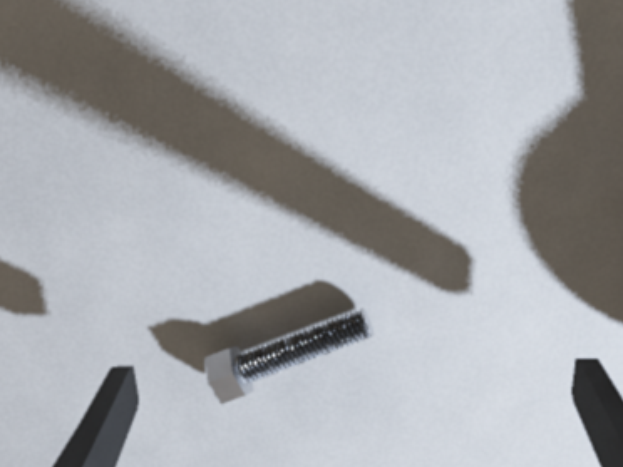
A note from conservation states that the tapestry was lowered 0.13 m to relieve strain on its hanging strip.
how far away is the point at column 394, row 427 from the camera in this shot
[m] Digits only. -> 0.157
